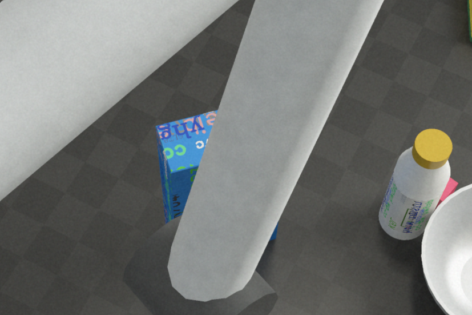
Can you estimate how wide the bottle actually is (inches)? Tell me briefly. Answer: The span of the bottle from edge to edge is 1.7 inches.
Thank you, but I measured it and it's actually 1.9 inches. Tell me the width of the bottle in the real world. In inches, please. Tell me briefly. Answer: Edge to edge, the bottle spans 1.9 inches.
